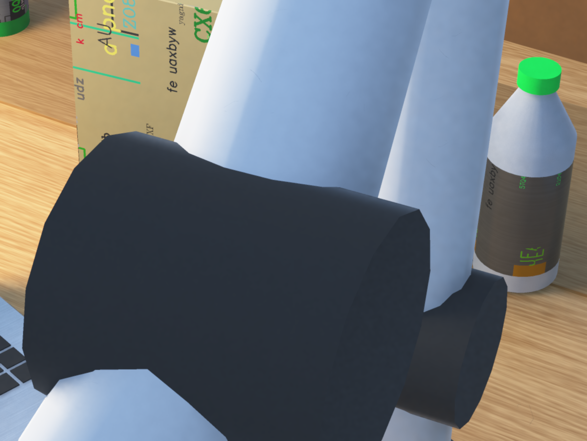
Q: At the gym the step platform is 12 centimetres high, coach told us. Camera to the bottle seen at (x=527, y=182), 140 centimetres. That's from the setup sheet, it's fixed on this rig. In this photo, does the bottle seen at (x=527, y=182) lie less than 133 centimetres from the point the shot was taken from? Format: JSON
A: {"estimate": false}
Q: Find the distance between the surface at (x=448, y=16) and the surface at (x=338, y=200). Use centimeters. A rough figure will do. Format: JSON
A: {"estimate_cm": 42}
